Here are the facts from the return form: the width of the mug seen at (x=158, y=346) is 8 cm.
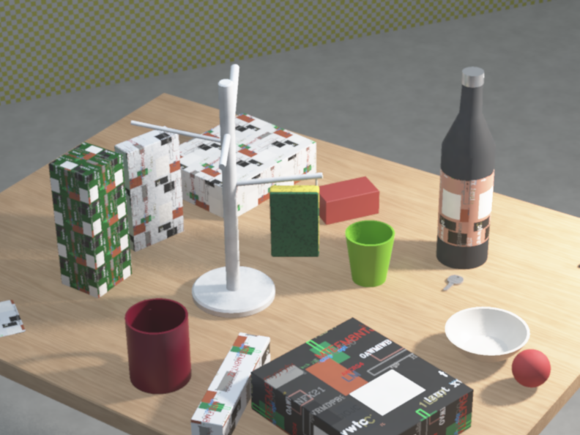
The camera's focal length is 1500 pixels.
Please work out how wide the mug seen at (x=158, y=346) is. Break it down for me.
Physical size ≈ 8.0 cm, as given
So the width is 8.0 cm.
